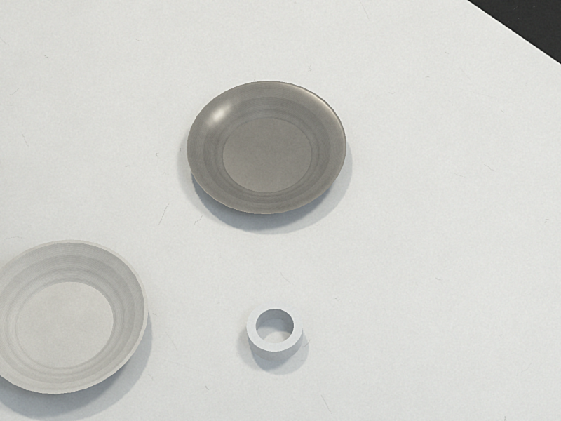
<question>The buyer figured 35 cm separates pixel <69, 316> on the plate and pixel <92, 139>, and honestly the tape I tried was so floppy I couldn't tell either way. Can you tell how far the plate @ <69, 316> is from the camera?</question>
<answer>In camera coordinates, the plate @ <69, 316> has a depth of 114.7 cm.</answer>
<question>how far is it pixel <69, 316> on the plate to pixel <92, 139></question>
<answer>A string stretched from pixel <69, 316> on the plate to pixel <92, 139> would measure 18.5 cm.</answer>
